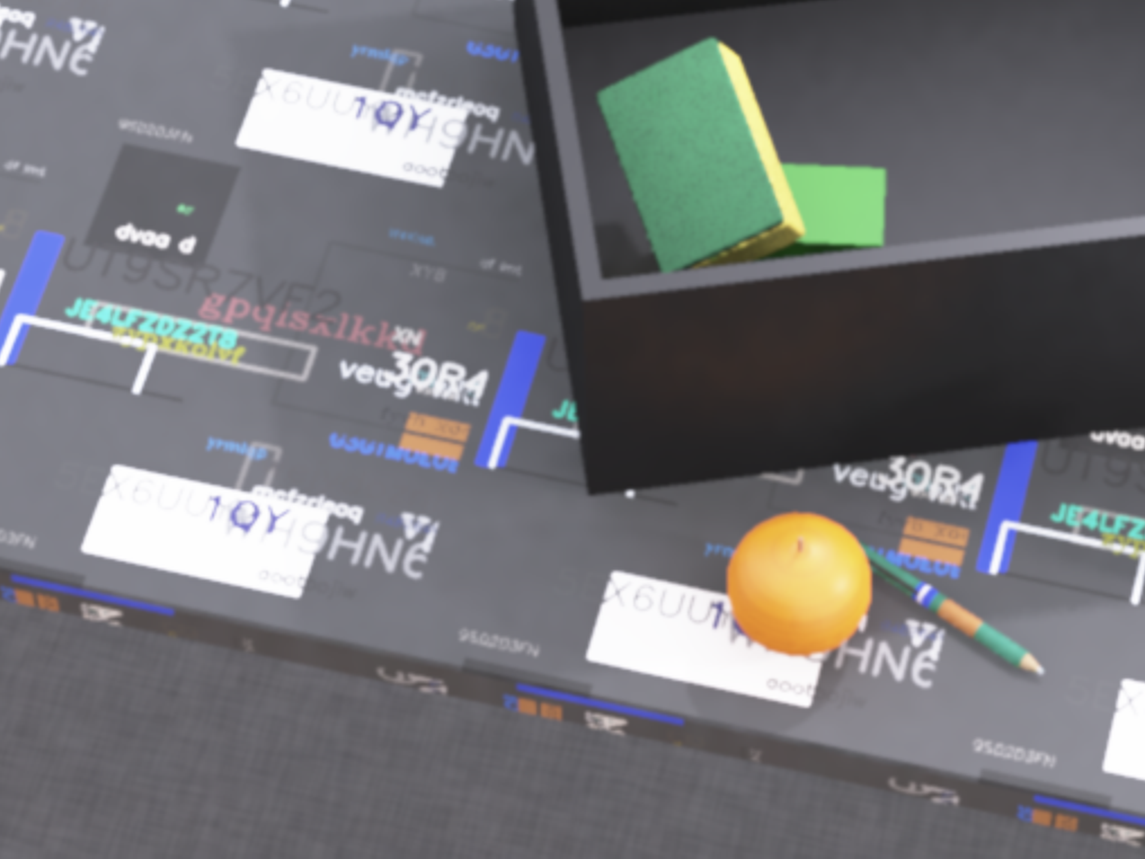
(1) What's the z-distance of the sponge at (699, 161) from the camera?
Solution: Close to 2.32 meters.
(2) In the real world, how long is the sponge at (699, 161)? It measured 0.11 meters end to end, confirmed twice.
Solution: 0.11 meters end to end.
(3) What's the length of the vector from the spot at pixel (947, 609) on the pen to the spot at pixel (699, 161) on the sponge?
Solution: It comes to 0.26 meters.
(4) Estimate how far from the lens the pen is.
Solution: Depth: 2.36 meters.
